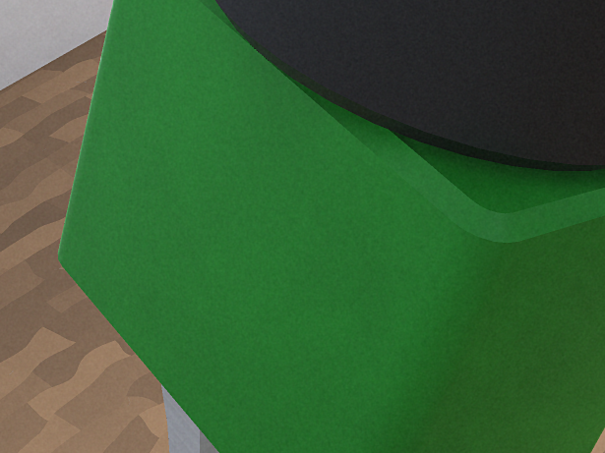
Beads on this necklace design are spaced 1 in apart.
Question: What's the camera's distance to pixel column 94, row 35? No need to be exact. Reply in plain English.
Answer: The z-distance from the camera to pixel column 94, row 35 is 41 in.

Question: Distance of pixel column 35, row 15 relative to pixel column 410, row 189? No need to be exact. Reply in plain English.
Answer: A string stretched from pixel column 410, row 189 to pixel column 35, row 15 would measure 35 in.

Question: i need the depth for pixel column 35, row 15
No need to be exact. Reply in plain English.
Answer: Pixel column 35, row 15 sits 39 in from the camera.

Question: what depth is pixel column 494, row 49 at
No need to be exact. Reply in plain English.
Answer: Measured from the camera, pixel column 494, row 49 is 5 in away.

